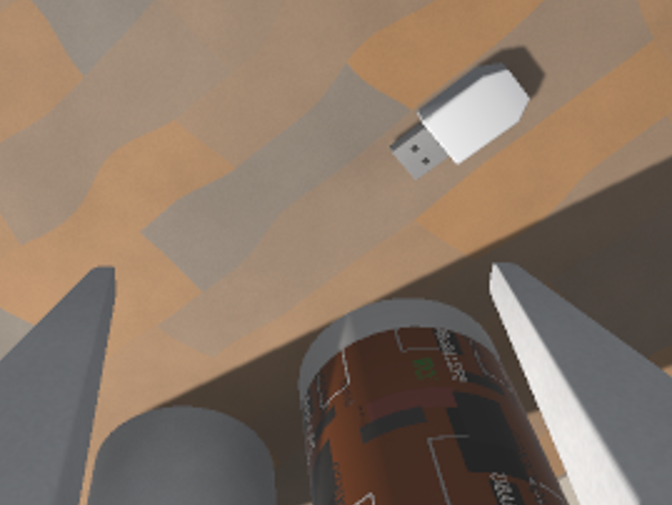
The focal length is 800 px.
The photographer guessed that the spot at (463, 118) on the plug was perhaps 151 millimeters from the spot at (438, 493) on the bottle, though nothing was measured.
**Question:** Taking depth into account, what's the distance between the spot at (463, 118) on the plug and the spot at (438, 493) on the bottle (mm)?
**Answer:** 97 millimeters

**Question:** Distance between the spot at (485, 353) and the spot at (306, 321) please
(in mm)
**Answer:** 56 millimeters

